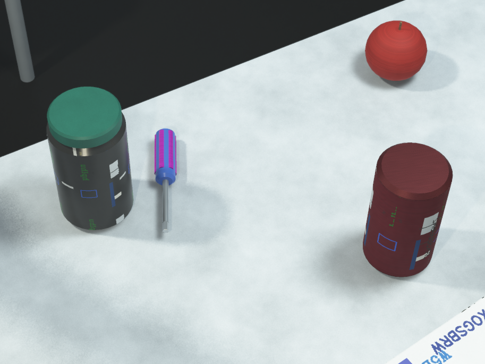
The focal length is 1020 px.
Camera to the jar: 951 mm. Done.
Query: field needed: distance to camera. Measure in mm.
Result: 951 mm.
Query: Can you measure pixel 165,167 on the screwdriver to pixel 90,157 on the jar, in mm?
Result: 134 mm.
